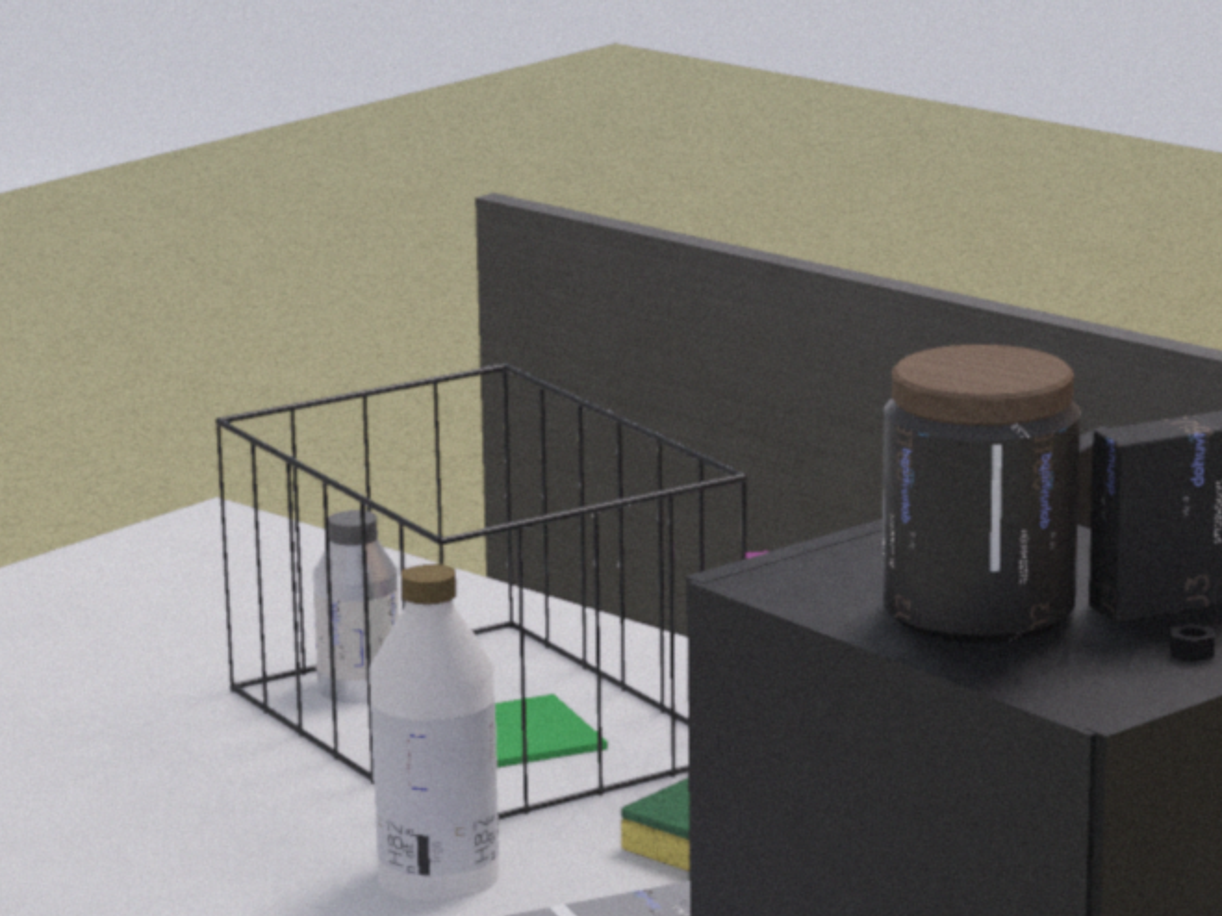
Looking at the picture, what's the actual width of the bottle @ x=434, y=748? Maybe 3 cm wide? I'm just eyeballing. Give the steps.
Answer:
Depth ~ 221.2 cm
Edges: (374, 734), (494, 730)
Size in the image = sqrt((494 - 374)**2 + (734 - 730)**2) = 120 px
Focal length ~ 4090 px
Actual size = depth * size in the image / focal length = 221.2 * 120 / 4090 = 6.5 cm
